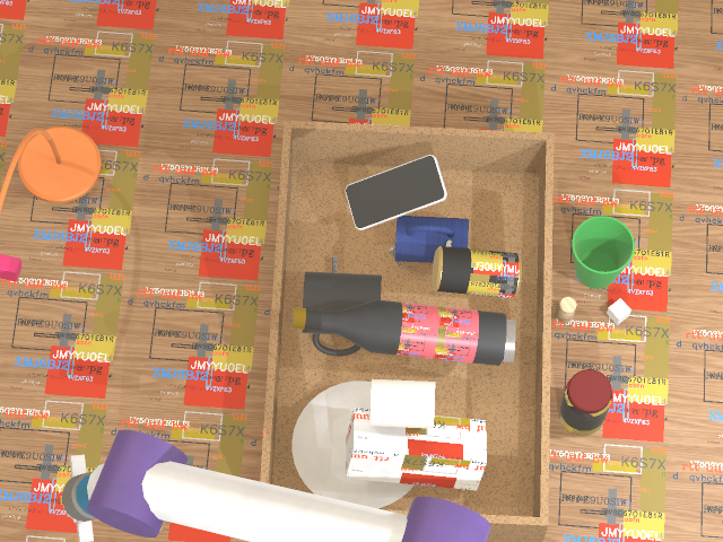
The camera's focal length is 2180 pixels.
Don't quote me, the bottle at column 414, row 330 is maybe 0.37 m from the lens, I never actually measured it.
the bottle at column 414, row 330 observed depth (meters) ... 3.07
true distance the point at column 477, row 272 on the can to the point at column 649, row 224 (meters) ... 0.32
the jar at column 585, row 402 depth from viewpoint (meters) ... 3.07
